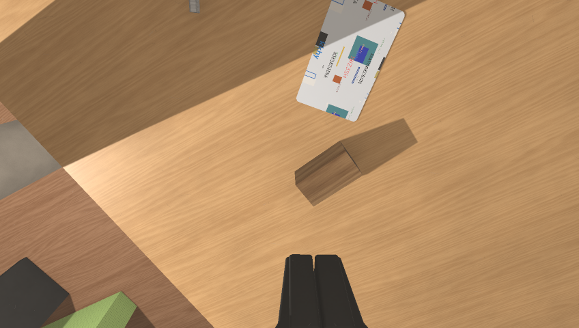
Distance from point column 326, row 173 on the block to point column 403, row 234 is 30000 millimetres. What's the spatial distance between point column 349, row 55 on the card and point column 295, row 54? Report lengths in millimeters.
~41 millimetres.
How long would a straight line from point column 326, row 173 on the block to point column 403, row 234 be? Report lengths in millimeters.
That 30000 millimetres doesn't fit this picture. I'd estimate 121 millimetres.
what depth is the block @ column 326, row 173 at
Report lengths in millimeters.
~218 millimetres.
